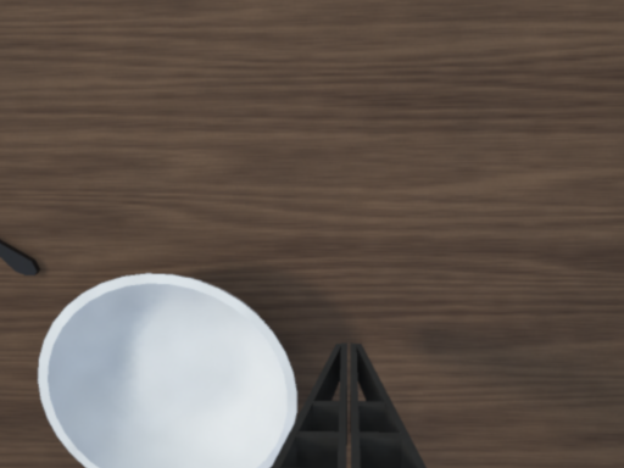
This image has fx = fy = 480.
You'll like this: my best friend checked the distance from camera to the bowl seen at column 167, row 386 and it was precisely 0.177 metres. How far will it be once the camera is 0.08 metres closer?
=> 0.097 metres.
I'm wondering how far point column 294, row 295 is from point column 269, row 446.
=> 0.049 metres.
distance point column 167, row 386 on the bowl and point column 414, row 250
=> 0.101 metres.
